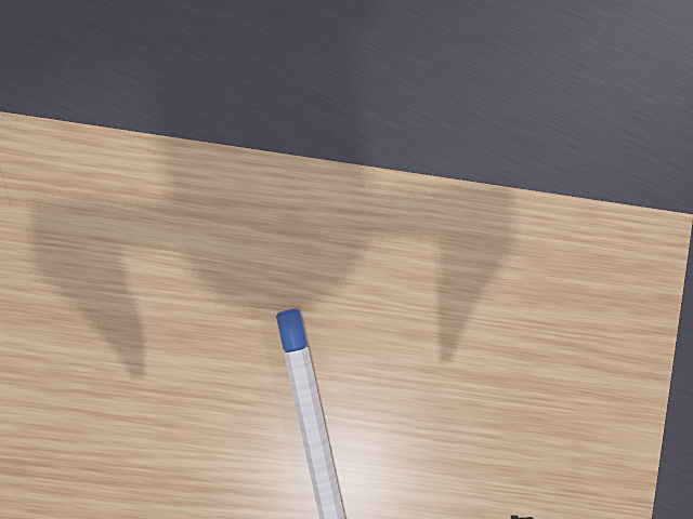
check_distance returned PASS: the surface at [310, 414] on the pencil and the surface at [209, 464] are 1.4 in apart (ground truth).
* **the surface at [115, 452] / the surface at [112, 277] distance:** 2.1 in
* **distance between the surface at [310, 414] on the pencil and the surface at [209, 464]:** 1.4 in
